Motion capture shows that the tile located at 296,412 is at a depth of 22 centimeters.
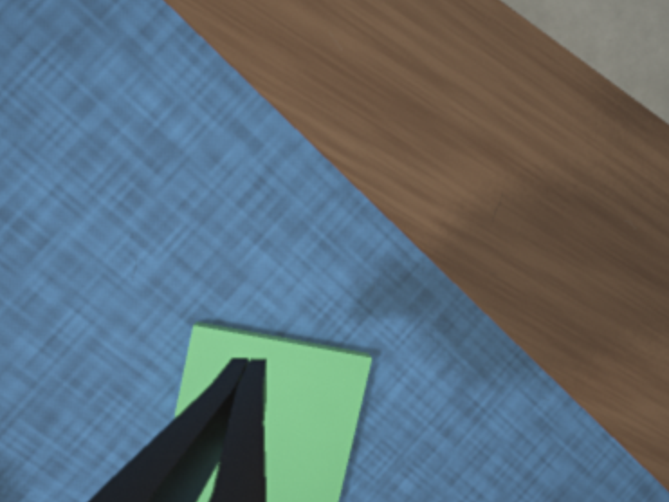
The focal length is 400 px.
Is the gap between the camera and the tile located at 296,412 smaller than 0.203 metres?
no
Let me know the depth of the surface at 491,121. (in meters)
0.237
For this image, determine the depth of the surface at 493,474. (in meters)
0.248
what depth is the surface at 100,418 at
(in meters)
0.215
